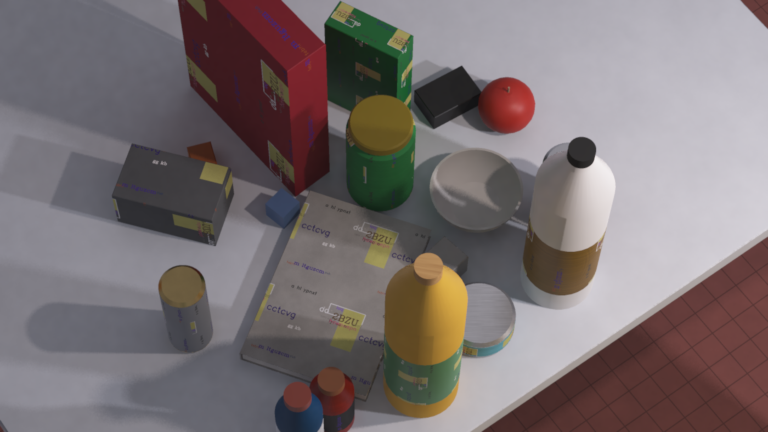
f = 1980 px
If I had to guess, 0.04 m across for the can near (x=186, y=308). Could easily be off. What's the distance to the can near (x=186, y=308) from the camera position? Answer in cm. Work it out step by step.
Actual size ~ 5.1 cm
Edge pixels: (163, 312), (208, 305)
Apparent size = sqrt((208 - 163)**2 + (312 - 305)**2) = 46 px
Depth = focal length * actual size / apparent size = 1980 * 5.1 / 46 = 219.5 cm
